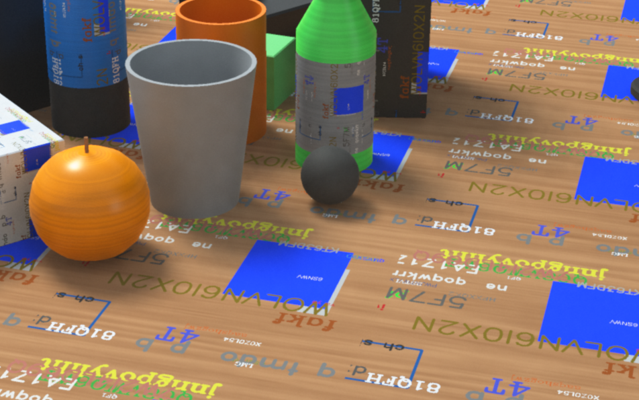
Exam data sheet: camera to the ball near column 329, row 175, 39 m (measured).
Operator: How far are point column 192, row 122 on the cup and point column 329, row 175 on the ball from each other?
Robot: 4 inches.
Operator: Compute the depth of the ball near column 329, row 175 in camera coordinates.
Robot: Roughly 38.6 inches. The 39 m figure must have the wrong number or unit.
